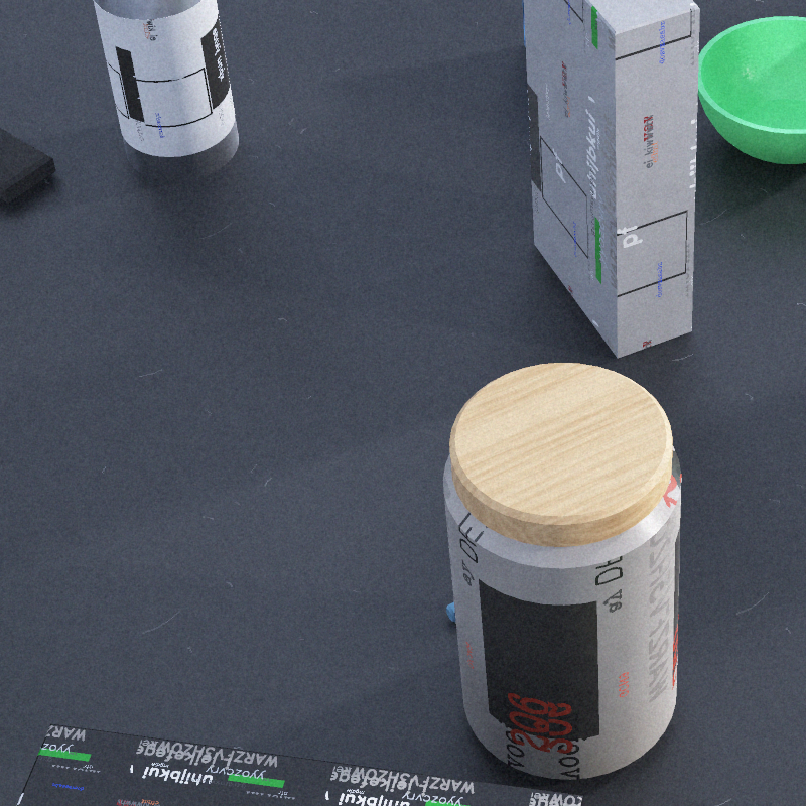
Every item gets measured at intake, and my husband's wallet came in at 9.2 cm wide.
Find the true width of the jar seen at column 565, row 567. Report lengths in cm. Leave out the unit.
7.8

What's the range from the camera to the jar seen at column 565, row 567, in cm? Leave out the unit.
72

